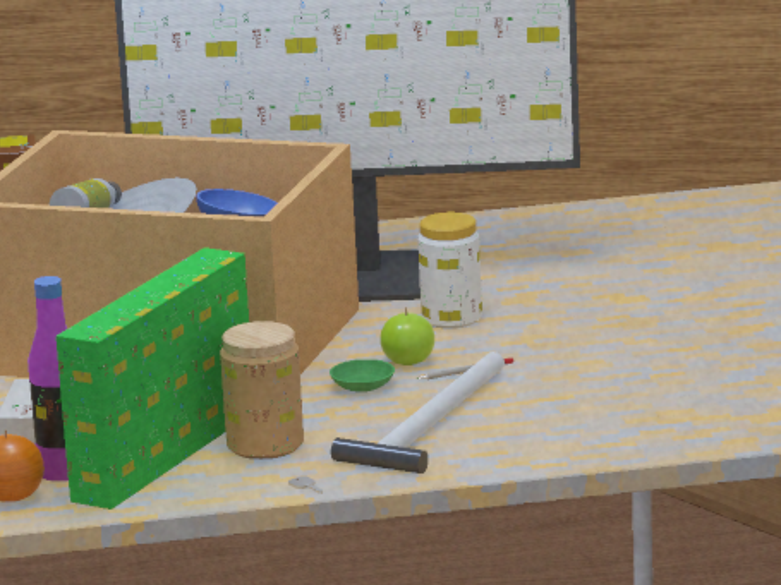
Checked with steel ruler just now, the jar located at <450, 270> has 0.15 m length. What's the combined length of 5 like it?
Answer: 0.75 m
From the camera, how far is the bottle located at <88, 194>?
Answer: around 4.49 m
